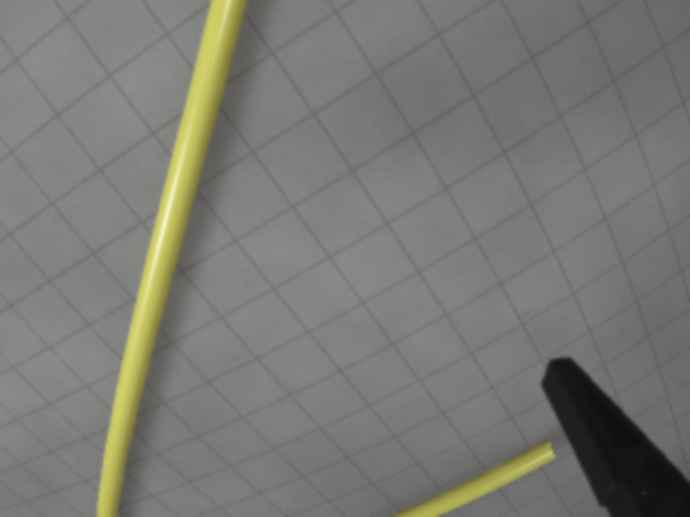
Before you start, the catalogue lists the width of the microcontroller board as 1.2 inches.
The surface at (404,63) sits 4.6 inches from the camera.
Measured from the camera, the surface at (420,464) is 6.9 inches away.
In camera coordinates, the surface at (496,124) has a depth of 4.9 inches.
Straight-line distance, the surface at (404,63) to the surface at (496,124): 0.9 inches.
